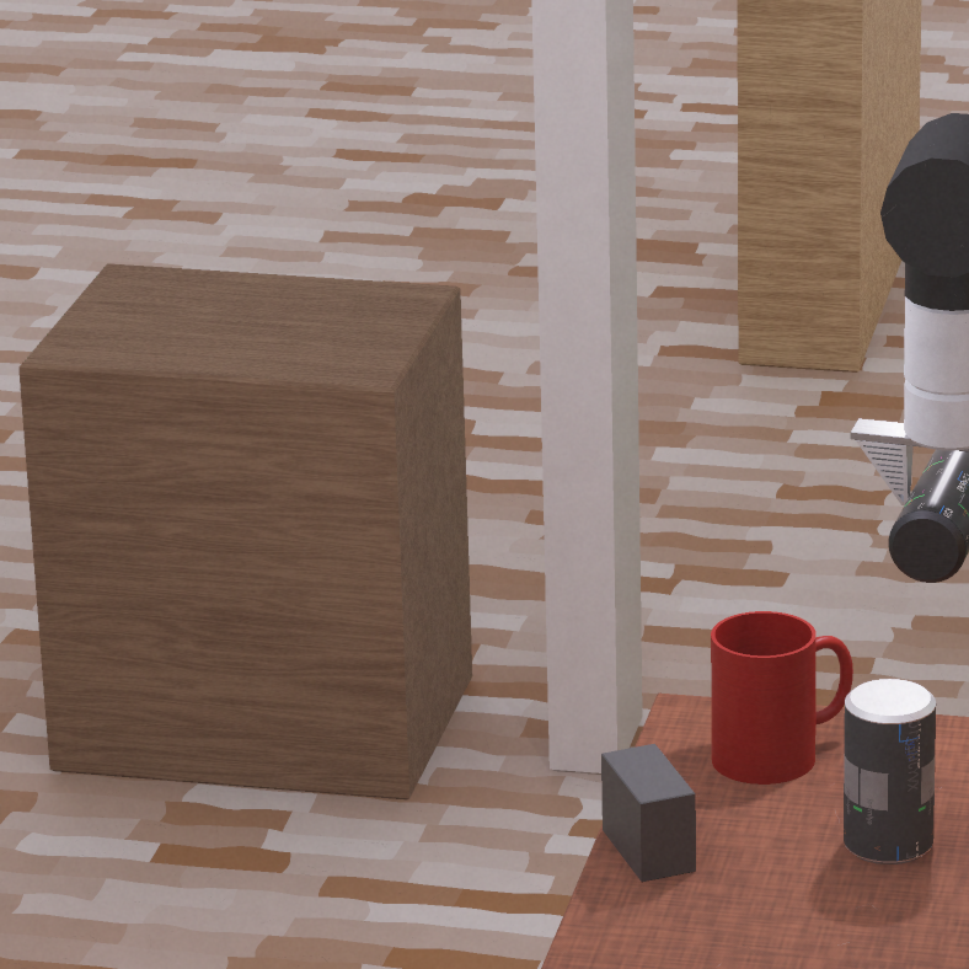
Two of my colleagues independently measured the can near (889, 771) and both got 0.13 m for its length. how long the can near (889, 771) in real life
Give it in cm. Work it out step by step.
Actual size = 13.0 cm (given)
No estimate is needed, so the answer is 13.0 cm.
